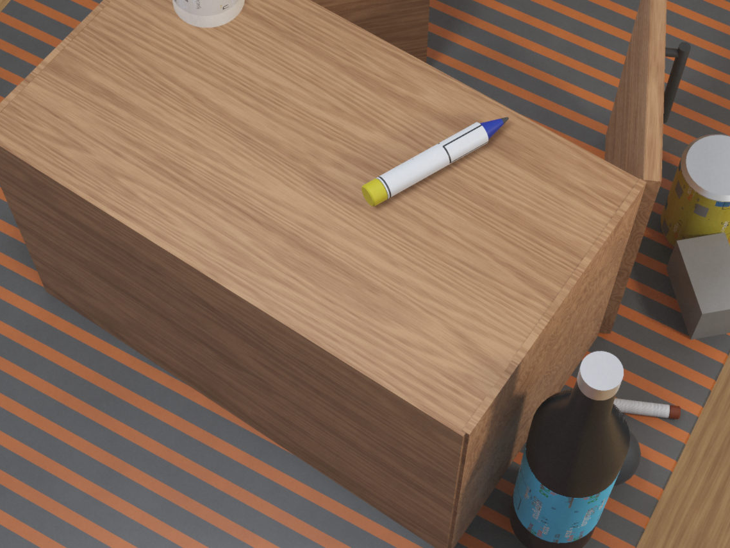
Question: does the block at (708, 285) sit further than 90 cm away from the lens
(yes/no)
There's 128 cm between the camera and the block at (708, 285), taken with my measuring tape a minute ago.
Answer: yes

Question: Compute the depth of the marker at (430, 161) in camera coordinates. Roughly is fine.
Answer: 107 cm.

